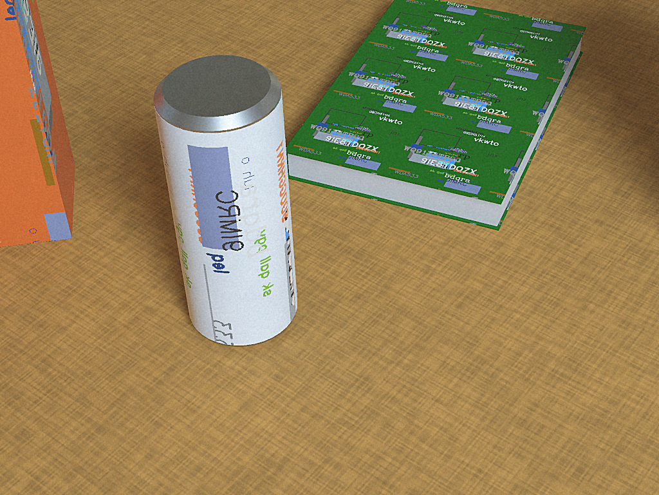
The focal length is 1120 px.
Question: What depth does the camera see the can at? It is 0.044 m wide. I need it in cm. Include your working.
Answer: True size = 4.4 cm, as given
Opposite edges: (171, 205), (289, 196)
Apparent size = √((289 − 171)² + (205 − 196)²) = 118 px
Depth = focal length × true size ÷ apparent size = 1120 × 4.4 ÷ 118 = 41.8 cm
